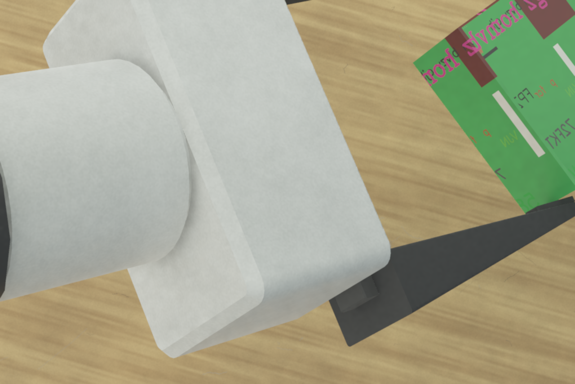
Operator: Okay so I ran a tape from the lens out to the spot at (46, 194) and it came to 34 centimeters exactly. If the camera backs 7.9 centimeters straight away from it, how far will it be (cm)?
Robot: 41.9 centimeters.
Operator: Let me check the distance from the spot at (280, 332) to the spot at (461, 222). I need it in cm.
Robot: Around 9.9 centimeters.
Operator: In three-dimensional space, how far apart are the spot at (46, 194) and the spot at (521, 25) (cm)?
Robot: Around 21.8 centimeters.
